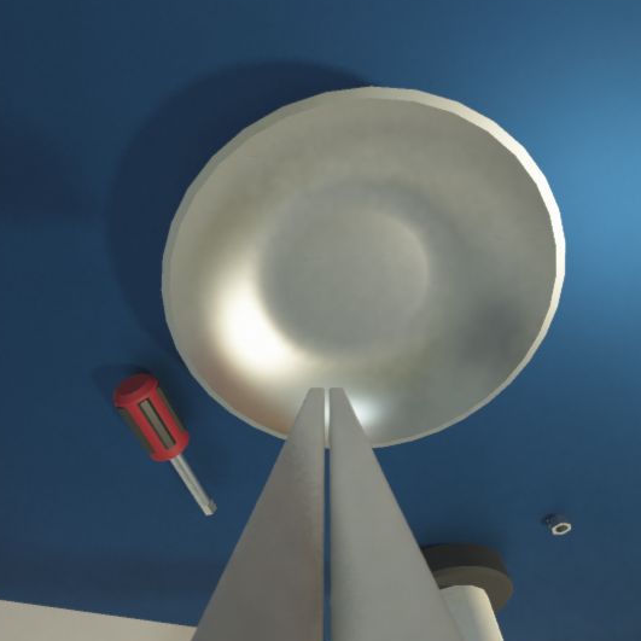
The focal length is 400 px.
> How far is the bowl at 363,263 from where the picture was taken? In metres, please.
0.18
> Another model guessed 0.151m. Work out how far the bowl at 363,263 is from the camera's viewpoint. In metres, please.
0.18
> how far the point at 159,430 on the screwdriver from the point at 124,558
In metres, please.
0.17
